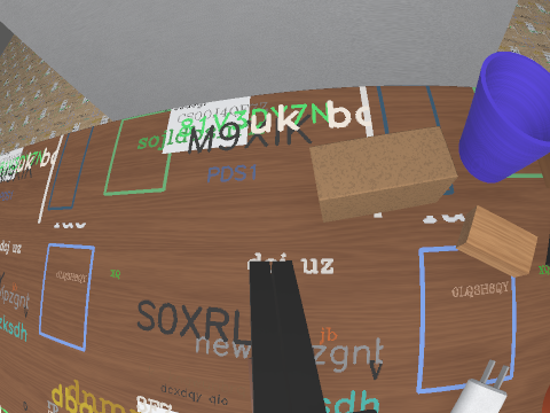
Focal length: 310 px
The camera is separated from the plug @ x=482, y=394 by 130 mm.
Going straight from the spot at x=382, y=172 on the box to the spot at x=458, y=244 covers 77 mm.
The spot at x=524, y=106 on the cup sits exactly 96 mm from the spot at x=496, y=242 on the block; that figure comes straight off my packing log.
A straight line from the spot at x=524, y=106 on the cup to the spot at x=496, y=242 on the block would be 96 mm long.
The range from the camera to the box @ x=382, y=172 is 158 mm.
